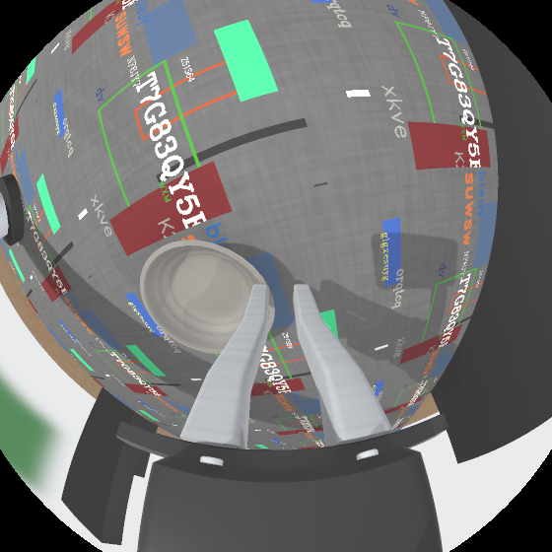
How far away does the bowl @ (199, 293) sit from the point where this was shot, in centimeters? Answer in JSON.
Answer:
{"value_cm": 13.2}
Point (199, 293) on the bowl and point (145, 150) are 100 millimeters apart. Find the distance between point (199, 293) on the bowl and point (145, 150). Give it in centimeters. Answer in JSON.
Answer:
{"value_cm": 10}
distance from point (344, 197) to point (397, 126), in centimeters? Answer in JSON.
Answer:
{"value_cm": 5.7}
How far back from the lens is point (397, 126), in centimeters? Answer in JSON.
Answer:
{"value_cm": 7.8}
